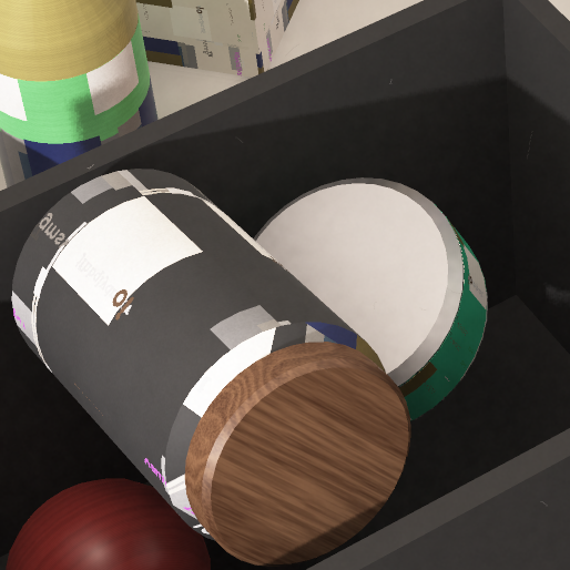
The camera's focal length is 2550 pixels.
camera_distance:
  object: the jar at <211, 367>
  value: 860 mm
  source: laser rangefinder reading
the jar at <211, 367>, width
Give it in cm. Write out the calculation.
Depth ≈ 86.0 cm (your figure)
Edge pixels: (122, 452), (295, 279)
Size in pixels = sqrt((295 - 122)^2 + (452 - 279)^2) = 245 px
Physical size = depth * size in pixels / focal length = 86.0 * 245 / 2550 = 8.3 cm
